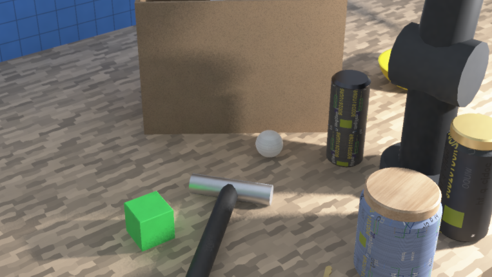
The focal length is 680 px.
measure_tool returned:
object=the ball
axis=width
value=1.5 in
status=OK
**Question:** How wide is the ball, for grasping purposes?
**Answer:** 1.5 in

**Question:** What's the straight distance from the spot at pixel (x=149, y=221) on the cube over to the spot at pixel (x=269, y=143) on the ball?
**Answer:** Approx. 9.3 in

